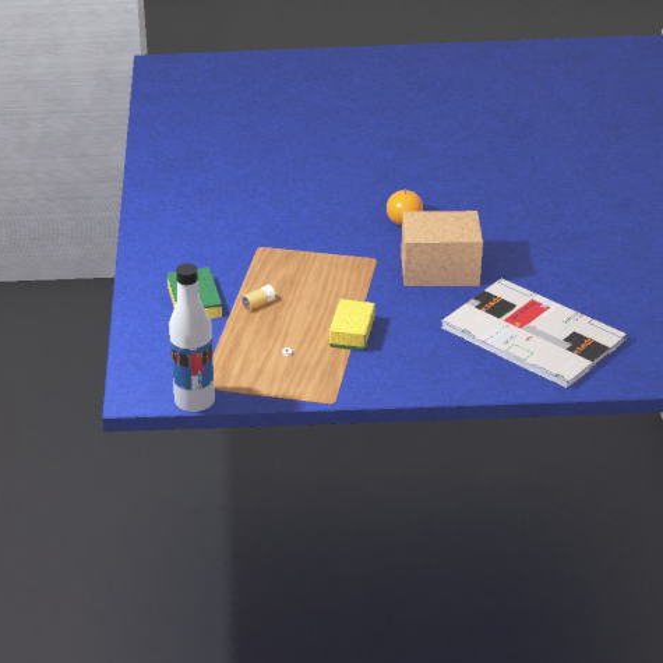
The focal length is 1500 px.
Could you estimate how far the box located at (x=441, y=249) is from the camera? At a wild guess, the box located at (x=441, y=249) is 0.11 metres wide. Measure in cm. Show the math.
Actual size ~ 12.7 cm
Edges: (402, 248), (482, 248)
Size in the image = 482 - 402 = 80 px
Distance = focal length * actual size / size in the image = 1500 * 12.7 / 80 = 238.1 cm
